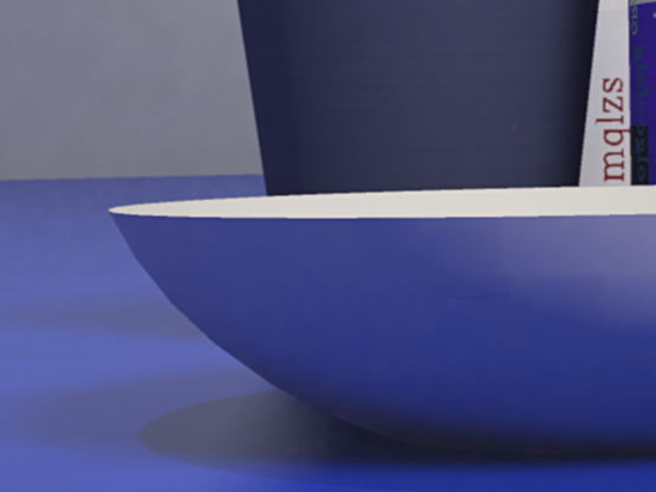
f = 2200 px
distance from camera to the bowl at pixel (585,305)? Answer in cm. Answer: The bowl at pixel (585,305) sits 29.4 cm from the camera.
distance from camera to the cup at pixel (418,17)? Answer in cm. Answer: The camera sees the cup at pixel (418,17) at a depth of 47.5 cm.
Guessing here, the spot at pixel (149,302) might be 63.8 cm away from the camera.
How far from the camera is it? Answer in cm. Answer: The range from the camera to the spot at pixel (149,302) is 68 cm.
